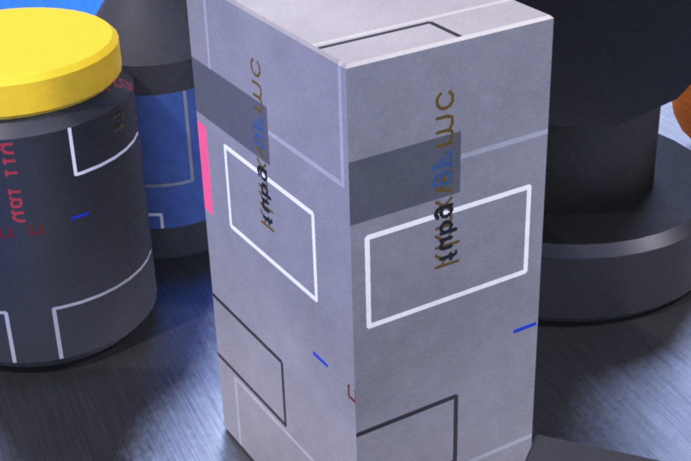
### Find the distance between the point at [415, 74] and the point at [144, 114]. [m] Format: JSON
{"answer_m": 0.234}

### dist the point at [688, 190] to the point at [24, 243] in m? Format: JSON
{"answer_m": 0.266}

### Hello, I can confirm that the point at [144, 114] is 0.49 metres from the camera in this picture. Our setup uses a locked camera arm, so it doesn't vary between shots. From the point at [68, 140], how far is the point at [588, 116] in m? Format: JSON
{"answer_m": 0.176}

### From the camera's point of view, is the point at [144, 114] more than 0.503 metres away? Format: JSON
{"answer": false}

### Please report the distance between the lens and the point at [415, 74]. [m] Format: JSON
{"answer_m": 0.293}

